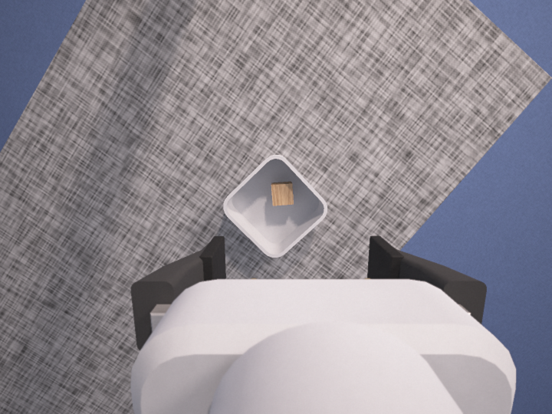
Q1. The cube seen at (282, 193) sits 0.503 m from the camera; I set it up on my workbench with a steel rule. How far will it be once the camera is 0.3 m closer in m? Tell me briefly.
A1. That would be 0.203 m.

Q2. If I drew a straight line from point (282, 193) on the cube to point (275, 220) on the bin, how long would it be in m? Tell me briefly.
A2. It comes to 0.068 m.

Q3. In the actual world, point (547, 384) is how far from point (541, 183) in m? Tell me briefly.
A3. It comes to 1.215 m.

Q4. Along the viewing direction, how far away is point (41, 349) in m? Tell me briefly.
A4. The depth is 0.608 m.

